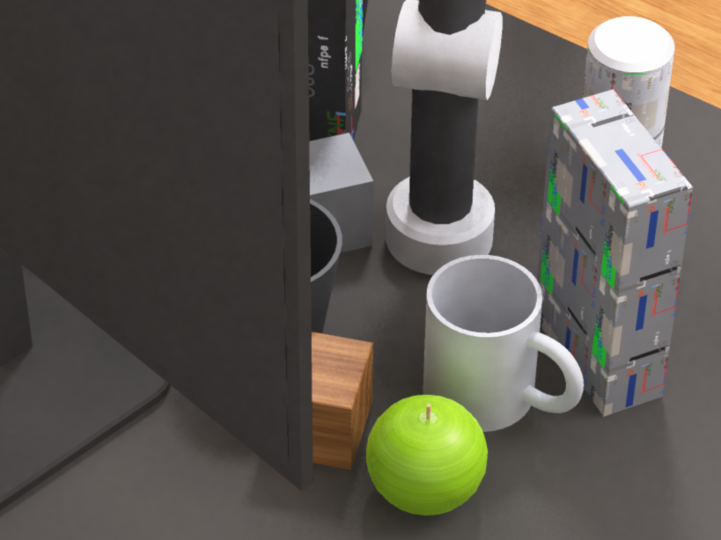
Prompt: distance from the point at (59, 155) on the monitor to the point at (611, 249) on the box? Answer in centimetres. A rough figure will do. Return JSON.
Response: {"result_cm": 33}

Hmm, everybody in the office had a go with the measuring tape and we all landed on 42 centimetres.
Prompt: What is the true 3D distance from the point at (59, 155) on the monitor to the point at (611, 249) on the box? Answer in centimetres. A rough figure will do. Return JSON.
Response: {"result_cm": 42}

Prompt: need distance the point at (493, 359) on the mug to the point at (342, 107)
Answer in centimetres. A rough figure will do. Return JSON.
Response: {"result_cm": 32}

